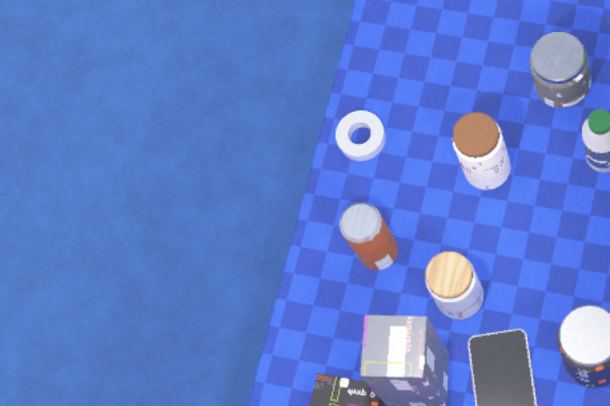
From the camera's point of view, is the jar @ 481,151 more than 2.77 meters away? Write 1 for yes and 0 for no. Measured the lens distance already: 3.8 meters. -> 1
